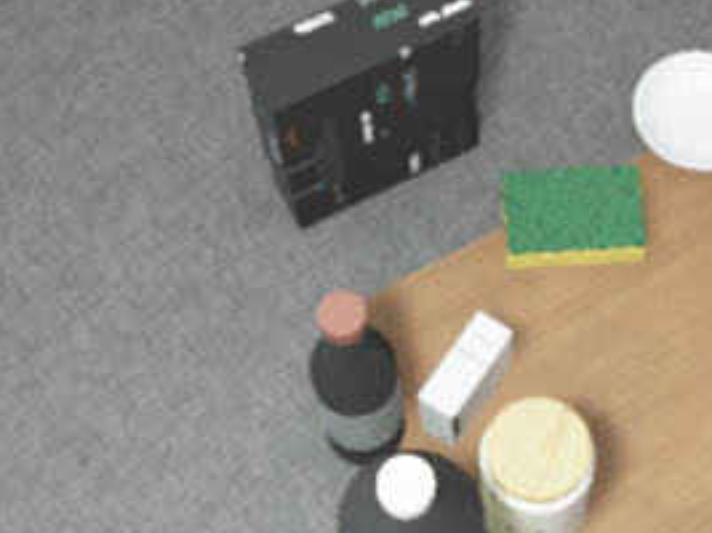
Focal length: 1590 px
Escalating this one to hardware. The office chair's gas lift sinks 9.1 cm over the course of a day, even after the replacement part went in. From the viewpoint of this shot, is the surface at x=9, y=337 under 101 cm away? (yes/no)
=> No
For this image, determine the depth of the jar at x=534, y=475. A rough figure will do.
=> 104 cm
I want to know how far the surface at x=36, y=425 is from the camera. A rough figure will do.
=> 124 cm
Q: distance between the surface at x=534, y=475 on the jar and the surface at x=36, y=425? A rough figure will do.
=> 41 cm
